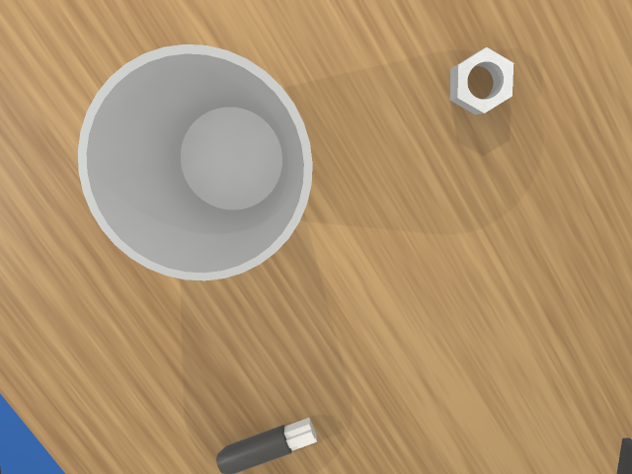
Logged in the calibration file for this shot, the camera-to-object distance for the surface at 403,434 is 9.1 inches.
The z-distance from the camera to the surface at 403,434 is 9.1 inches.
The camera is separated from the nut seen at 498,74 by 7.6 inches.
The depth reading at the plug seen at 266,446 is 8.6 inches.
